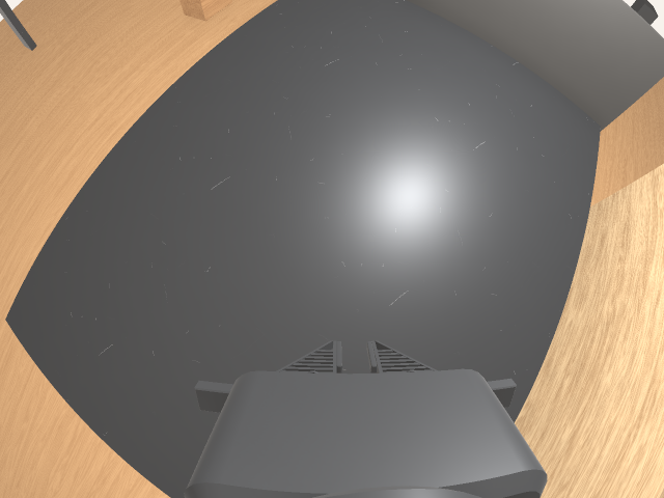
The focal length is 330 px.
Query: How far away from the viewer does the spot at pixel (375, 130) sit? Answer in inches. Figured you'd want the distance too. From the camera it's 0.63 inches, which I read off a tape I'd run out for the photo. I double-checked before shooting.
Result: I think there's been a mix-up: it looks like 22.2 inches, not 0.63 inches.
